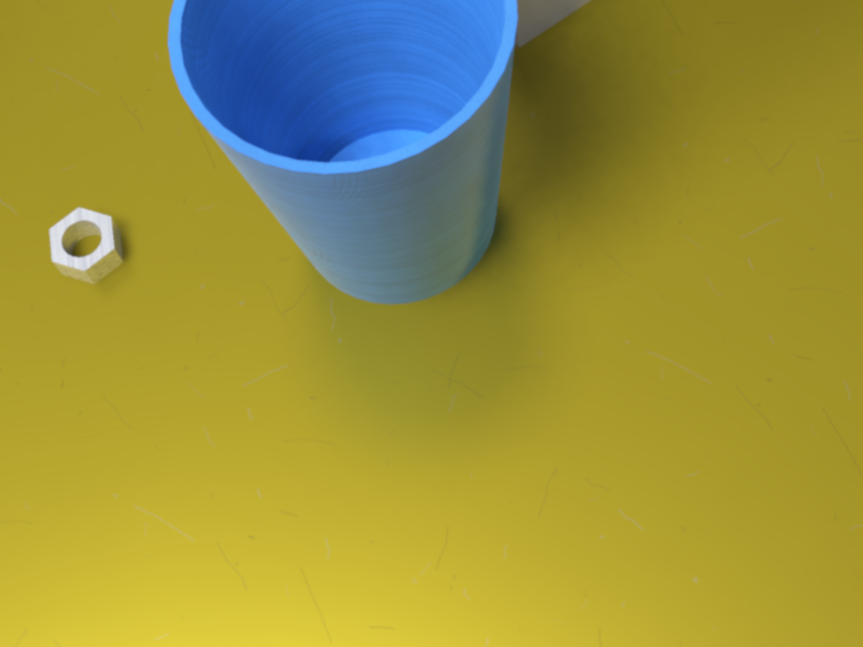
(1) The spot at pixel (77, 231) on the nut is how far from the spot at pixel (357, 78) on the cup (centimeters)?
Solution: 10.1 centimeters
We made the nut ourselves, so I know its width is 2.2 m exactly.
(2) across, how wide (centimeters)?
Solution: About 2.2 centimeters, going by the photo. Is 2.2 m a typo?
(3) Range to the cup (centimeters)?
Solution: 47.6 centimeters
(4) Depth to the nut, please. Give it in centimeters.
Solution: 49.2 centimeters
